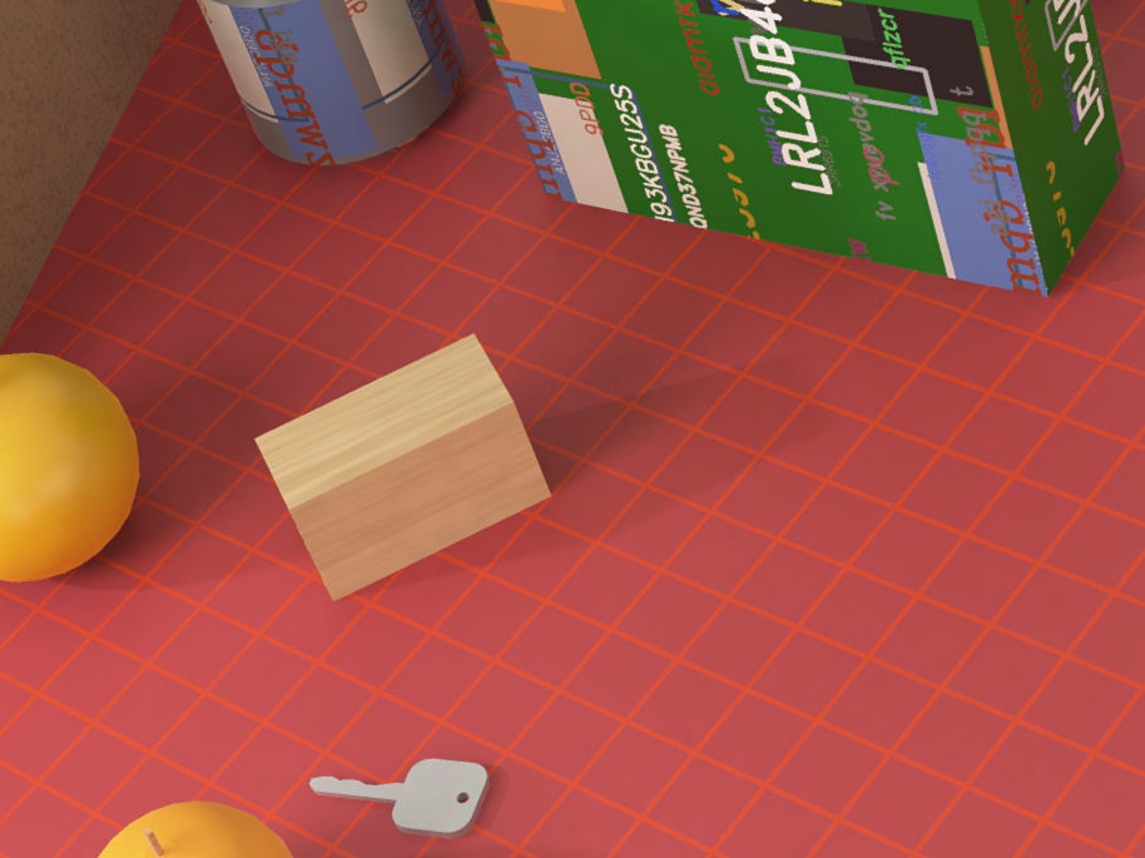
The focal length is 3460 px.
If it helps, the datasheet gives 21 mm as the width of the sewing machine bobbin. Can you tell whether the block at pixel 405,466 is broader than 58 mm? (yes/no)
Yes
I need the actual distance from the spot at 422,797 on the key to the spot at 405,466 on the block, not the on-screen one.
107 mm
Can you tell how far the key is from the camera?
1023 mm
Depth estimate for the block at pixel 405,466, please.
1068 mm
